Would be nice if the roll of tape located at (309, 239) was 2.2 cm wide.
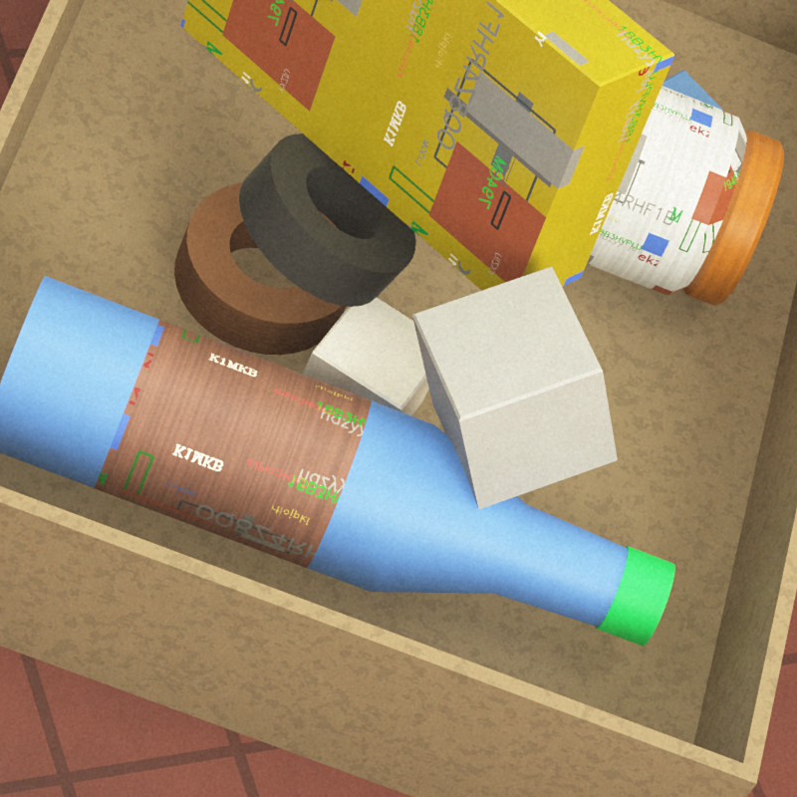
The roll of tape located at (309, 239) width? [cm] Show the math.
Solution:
Depth ≈ 116.8 cm
Edge pixels: (253, 169), (386, 286)
Size in the image = √((386 − 253)² + (286 − 169)²) = 177 px
Focal length ≈ 3410 px
Actual size = depth × size in the image / focal length = 116.8 × 177 / 3410 = 6.1 cm
